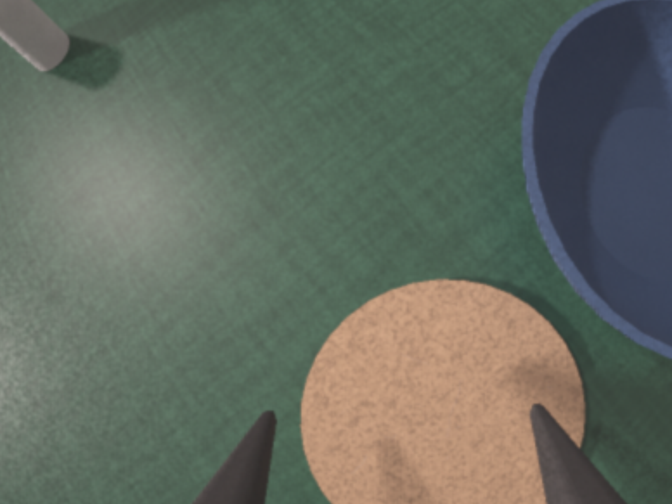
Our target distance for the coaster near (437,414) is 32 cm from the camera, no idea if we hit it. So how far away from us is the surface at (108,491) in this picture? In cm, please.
Somewhere near 16.2 cm.
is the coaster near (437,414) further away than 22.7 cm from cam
No.
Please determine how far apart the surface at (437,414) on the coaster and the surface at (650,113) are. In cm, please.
approx 13.2 cm
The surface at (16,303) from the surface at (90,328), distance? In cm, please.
I get 4.2 cm.
